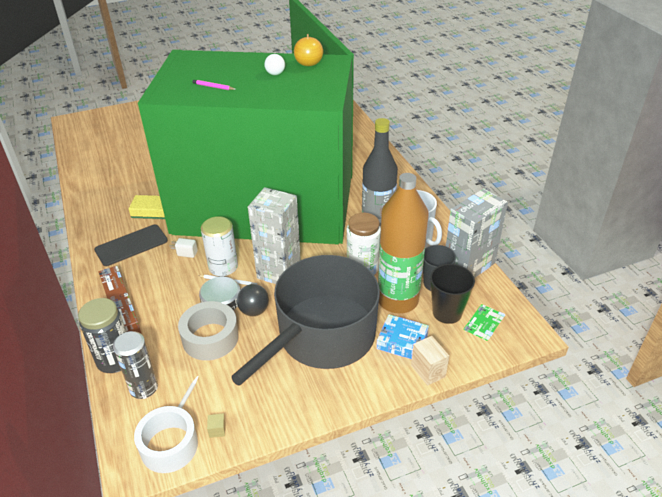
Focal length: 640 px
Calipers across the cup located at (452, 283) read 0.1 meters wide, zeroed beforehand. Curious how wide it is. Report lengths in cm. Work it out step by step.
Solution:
True size = 10.0 cm, as given
No estimate is needed, so the answer is 10.0 cm.
